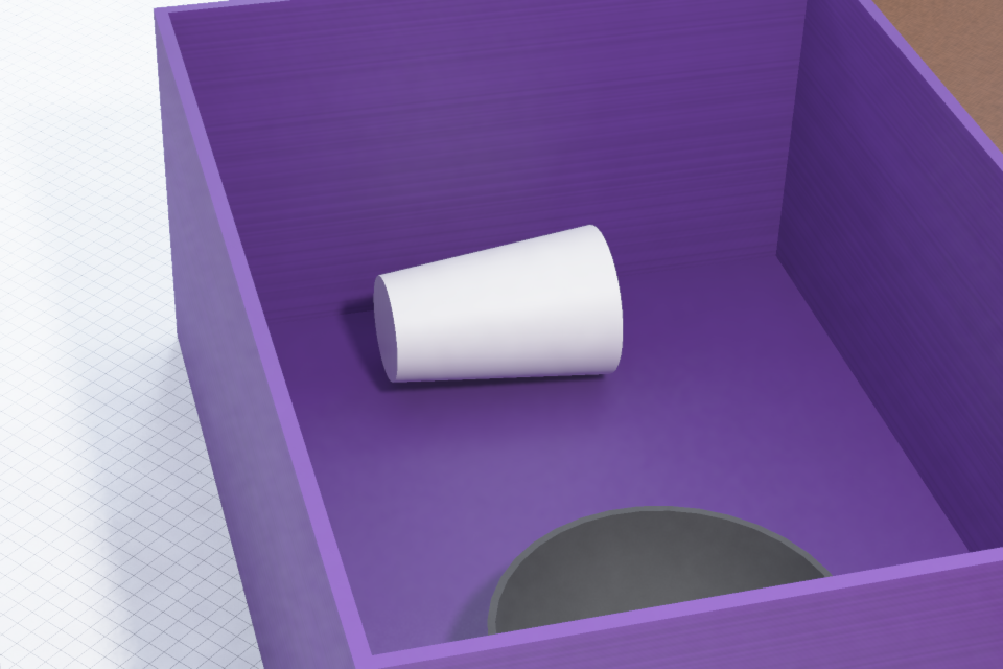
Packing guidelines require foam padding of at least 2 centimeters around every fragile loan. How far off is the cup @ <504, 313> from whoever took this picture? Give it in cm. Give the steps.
True size ≈ 5.7 cm
Opposite edges: (490, 249), (506, 377)
Size in the image = √((506 - 490)² + (377 - 249)²) = 129 px
Focal length ≈ 2220 px
Depth = focal length · true size / size in the image = 2220 · 5.7 / 129 = 98.1 cm
